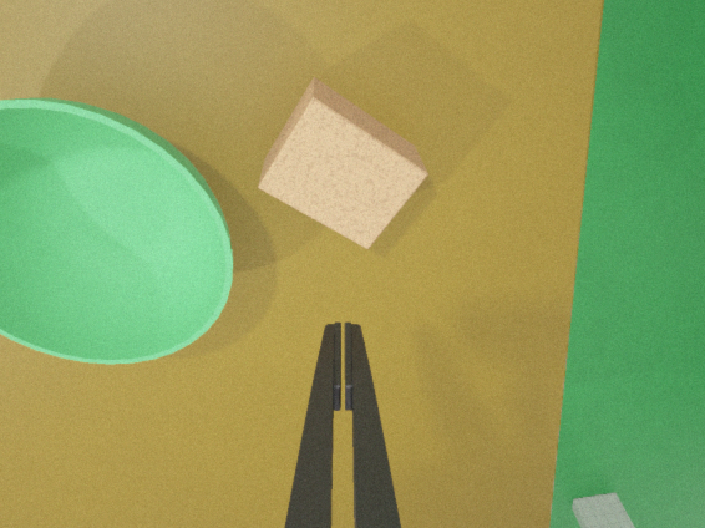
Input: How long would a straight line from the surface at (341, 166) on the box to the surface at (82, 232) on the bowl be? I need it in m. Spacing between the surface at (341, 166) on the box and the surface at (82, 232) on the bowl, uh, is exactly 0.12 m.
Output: 0.12 m
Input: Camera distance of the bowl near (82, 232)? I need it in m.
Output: Roughly 0.201 m
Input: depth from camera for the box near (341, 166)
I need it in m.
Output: Roughly 0.163 m
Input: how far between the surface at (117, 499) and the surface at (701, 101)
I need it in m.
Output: Roughly 0.873 m
